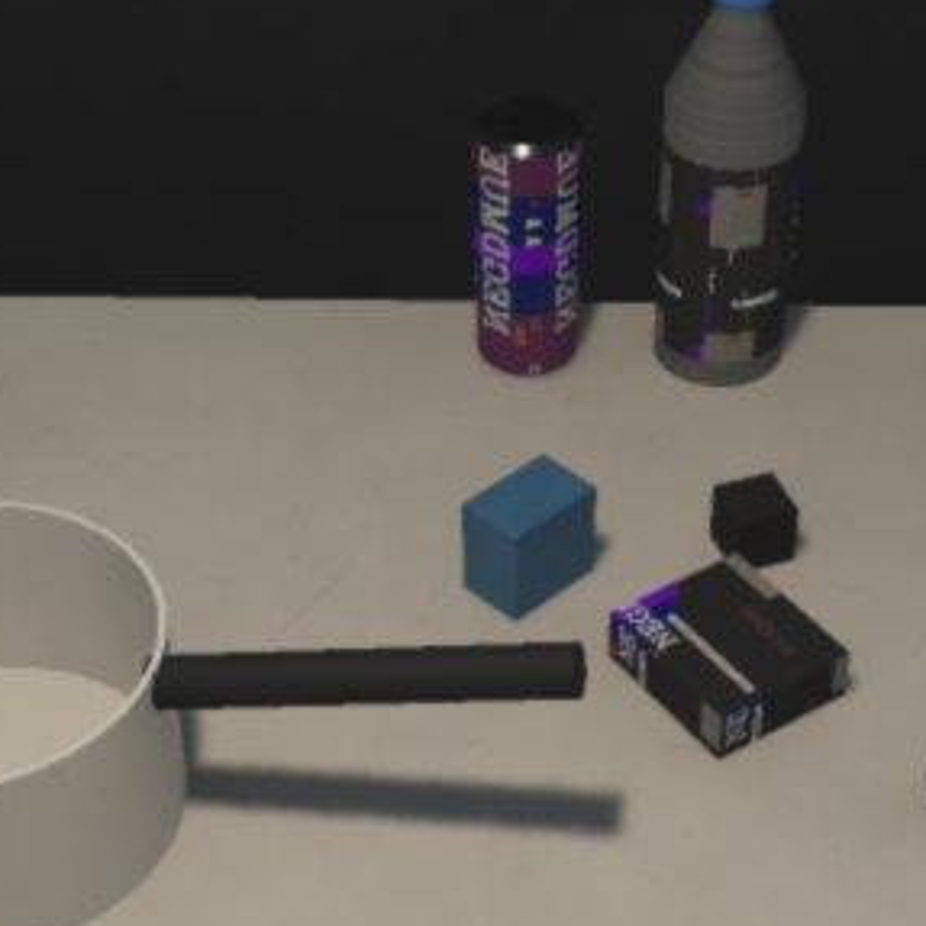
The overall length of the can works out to 13.9 centimetres.
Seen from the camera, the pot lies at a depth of 100.2 centimetres.
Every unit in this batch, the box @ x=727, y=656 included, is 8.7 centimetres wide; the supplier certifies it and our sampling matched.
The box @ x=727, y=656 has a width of 8.7 centimetres.
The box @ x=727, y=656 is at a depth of 100.7 centimetres.
